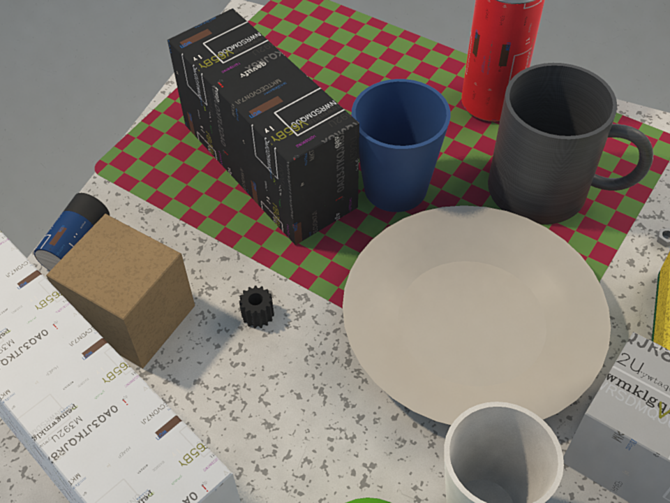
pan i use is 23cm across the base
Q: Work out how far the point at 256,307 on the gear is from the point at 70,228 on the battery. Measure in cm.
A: It's about 16.3cm.
